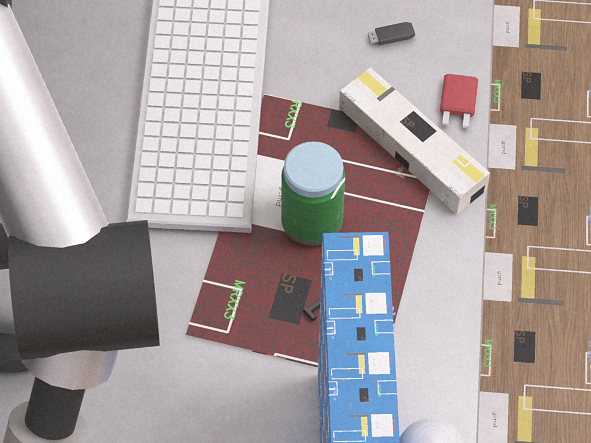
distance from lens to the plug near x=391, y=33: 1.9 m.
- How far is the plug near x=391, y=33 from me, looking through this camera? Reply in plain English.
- The z-distance from the camera to the plug near x=391, y=33 is 1.9 m.
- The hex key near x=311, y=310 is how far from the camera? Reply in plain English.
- The distance between the lens and the hex key near x=311, y=310 is 1.74 m.
